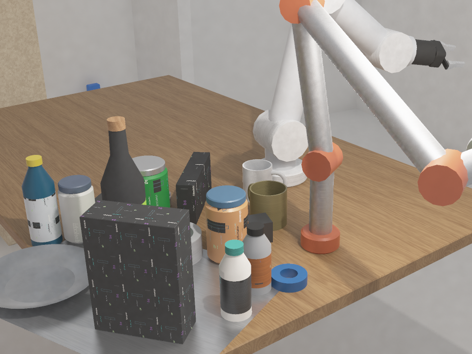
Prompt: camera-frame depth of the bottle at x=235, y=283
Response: Roughly 1027 mm.

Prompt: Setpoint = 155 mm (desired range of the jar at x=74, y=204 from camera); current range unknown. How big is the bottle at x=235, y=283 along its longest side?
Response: Roughly 138 mm.

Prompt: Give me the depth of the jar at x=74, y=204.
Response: Roughly 1270 mm.

